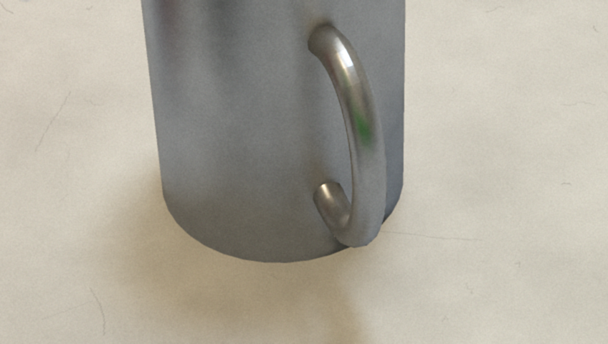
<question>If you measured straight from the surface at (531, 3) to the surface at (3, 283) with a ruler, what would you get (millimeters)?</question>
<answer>About 225 millimeters</answer>
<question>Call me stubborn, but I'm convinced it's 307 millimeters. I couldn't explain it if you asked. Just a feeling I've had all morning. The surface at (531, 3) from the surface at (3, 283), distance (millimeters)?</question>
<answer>About 225 millimeters</answer>
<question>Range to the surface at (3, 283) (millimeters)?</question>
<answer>About 568 millimeters</answer>
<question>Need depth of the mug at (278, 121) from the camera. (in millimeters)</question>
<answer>About 530 millimeters</answer>
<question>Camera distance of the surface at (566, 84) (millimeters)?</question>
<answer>About 630 millimeters</answer>
